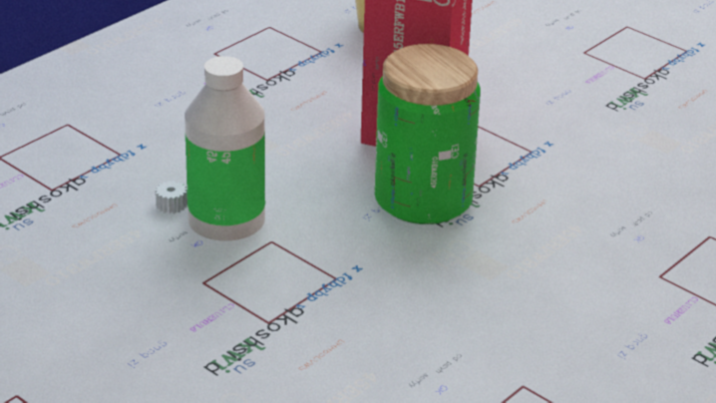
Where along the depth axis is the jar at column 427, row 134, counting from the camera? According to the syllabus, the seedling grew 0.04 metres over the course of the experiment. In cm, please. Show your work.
Real size ≈ 8.0 cm
Edge pixels: (377, 132), (477, 136)
Apparent size = √((477 − 377)² + (136 − 132)²) = 100 px
Focal length ≈ 1650 px
Depth = focal length × real size / apparent size = 1650 × 8.0 / 100 = 132.0 cm
